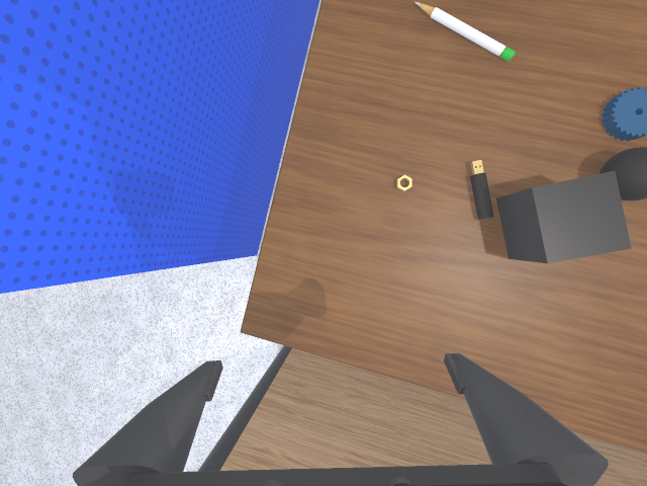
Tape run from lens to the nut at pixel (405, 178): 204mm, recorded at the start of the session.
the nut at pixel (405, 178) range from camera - 204mm
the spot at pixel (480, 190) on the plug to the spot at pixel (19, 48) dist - 295mm
